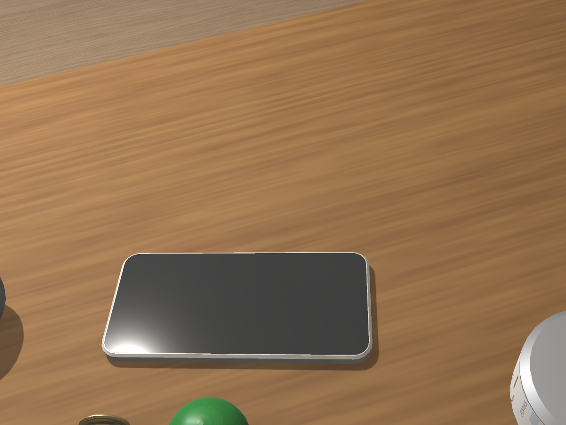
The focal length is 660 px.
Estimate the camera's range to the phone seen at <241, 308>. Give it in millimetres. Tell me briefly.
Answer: Close to 394 mm.
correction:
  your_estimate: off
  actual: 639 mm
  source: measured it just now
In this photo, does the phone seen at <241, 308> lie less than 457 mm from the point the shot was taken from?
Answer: No
